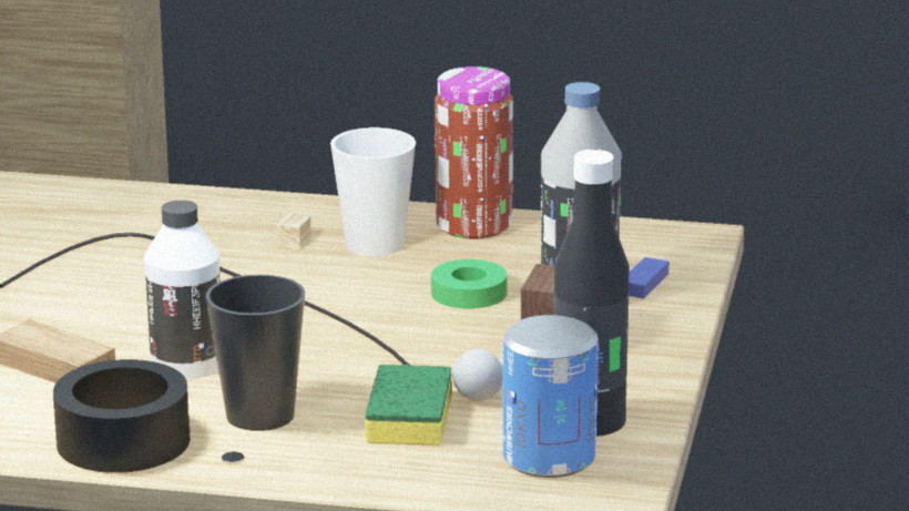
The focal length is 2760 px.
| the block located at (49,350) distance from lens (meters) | 2.31 |
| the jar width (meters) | 0.07 |
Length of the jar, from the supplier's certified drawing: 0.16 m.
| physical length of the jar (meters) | 0.16 |
